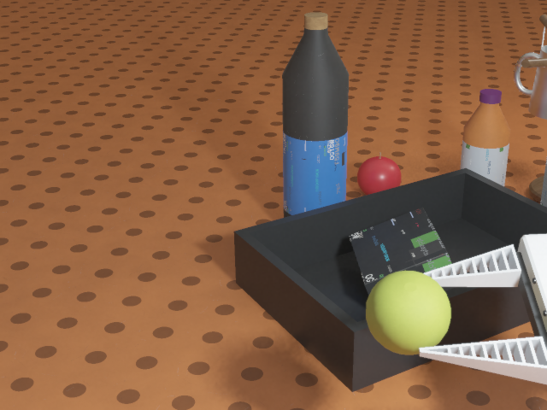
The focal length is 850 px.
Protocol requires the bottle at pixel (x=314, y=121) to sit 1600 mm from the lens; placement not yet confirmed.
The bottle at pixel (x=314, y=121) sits 1098 mm from the camera.
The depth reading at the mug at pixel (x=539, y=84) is 1329 mm.
